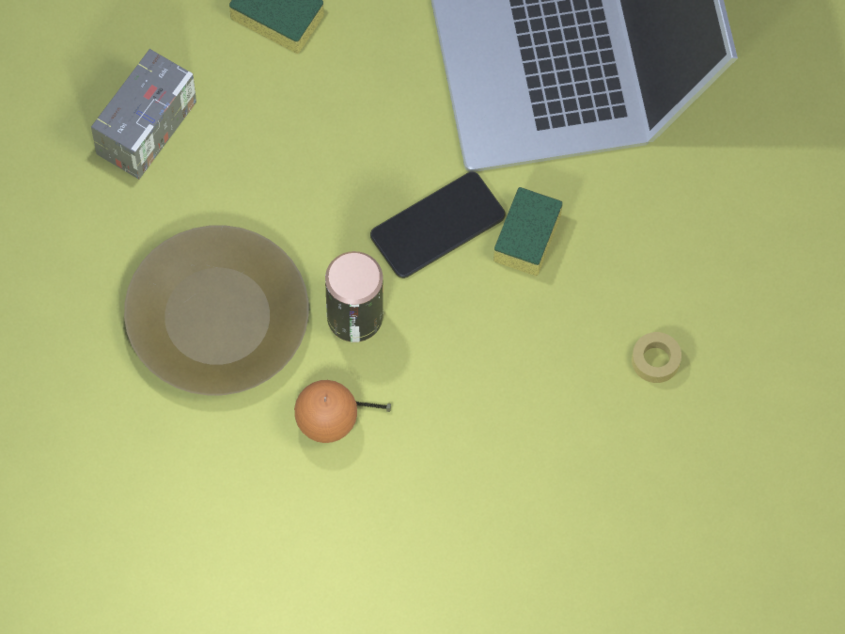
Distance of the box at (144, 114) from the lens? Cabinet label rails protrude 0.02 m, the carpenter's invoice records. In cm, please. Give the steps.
Physical size ~ 8.5 cm
Edge pixels: (116, 93), (171, 134)
Size in the image = sqrt((171 - 116)**2 + (134 - 93)**2) = 69 px
Focal length ~ 2990 px
Depth = focal length * physical size / size in the image = 2990 * 8.5 / 69 = 368.3 cm
